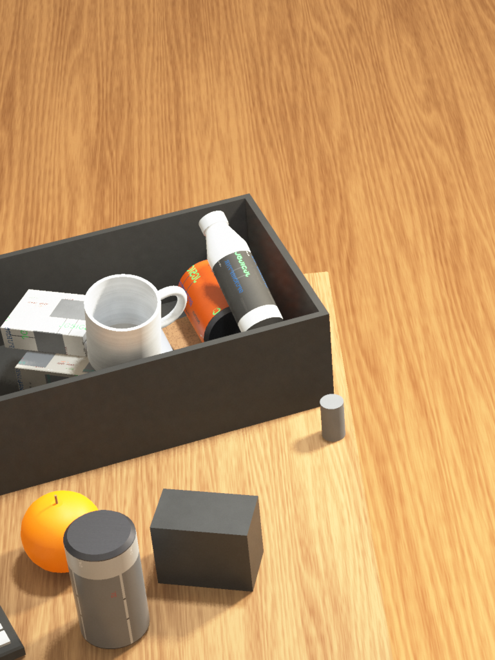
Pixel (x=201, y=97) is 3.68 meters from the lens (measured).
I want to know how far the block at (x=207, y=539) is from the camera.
1.59 meters
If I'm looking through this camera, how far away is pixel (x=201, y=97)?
3.68 meters
